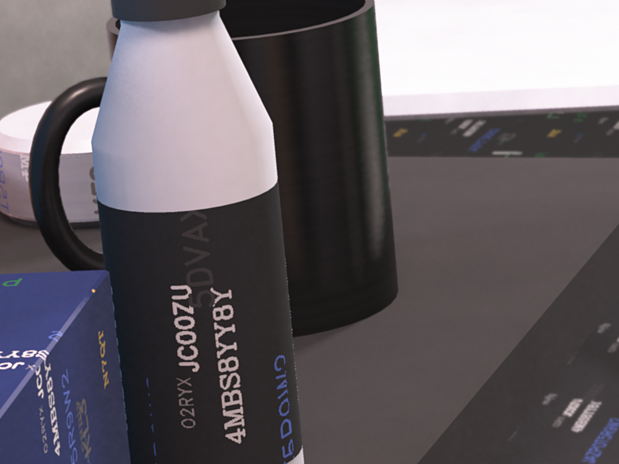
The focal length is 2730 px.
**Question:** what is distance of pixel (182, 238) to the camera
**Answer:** 711 millimetres

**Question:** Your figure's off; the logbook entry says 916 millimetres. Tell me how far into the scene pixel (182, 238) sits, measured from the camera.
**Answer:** 916 millimetres

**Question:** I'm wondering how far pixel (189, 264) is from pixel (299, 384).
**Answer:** 184 millimetres

